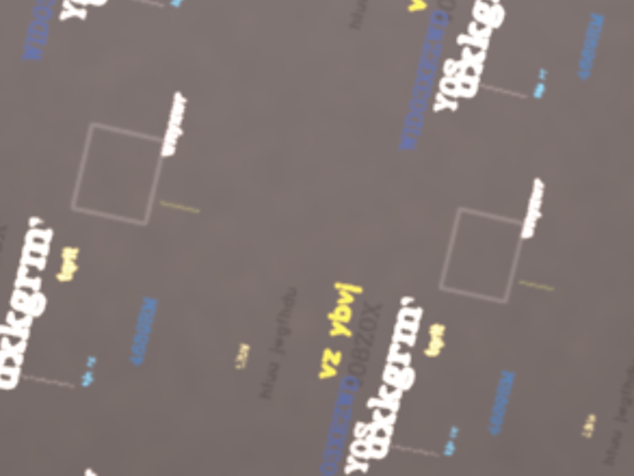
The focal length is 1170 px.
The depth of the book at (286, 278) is 0.183 m.
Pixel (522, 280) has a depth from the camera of 0.191 m.
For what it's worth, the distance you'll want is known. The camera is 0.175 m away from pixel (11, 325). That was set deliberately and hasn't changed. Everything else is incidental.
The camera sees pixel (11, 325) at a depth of 0.175 m.
